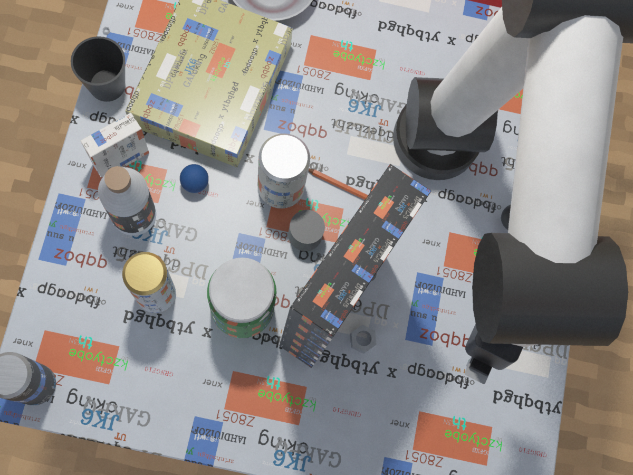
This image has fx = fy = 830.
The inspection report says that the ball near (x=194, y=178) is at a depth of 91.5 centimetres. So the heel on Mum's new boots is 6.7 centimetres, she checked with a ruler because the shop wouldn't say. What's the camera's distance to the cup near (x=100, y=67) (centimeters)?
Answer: 96.4
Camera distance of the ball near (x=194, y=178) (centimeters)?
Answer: 91.5
